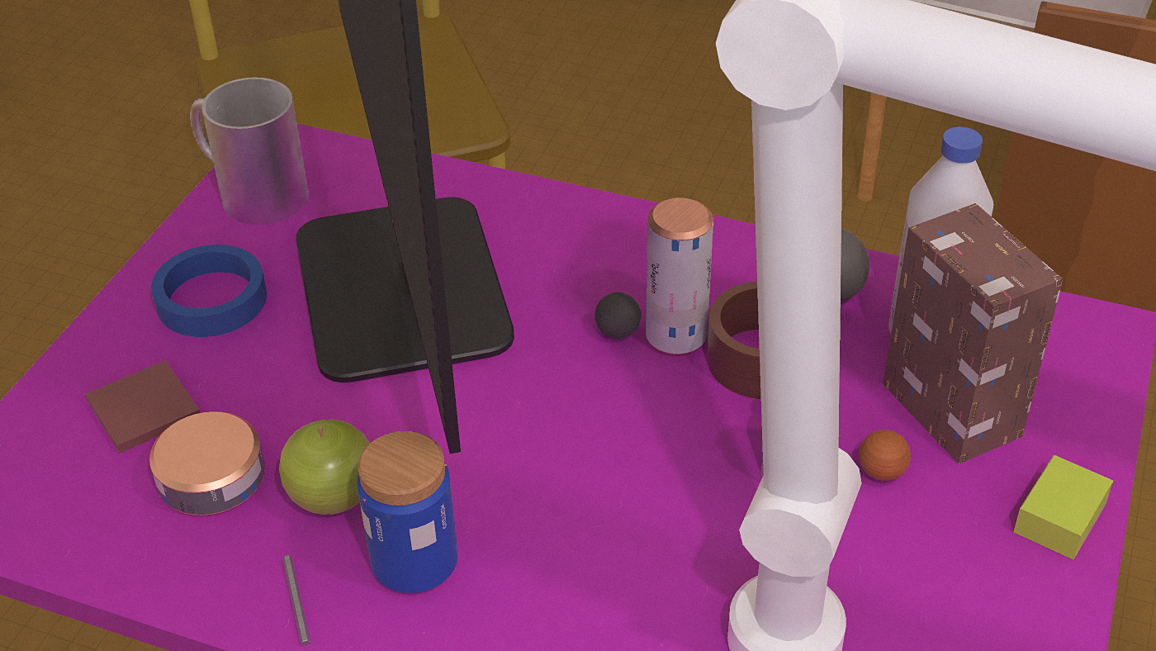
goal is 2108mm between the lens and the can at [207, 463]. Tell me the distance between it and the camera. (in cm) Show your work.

Actual size ~ 8.3 cm
Edges: (153, 476), (262, 451)
Apparent size = sqrt((262 - 153)**2 + (476 - 451)**2) = 112 px
Focal length ~ 1550 px
Depth = focal length * actual size / apparent size = 1550 * 8.3 / 112 = 114.9 cm
